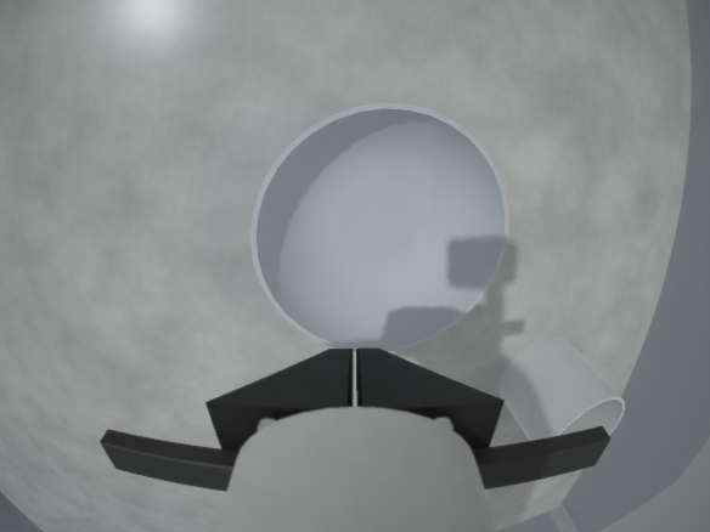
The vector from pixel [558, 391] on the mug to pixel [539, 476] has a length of 219 millimetres.
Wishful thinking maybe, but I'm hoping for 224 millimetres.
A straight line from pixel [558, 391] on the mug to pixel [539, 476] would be 219 millimetres long.
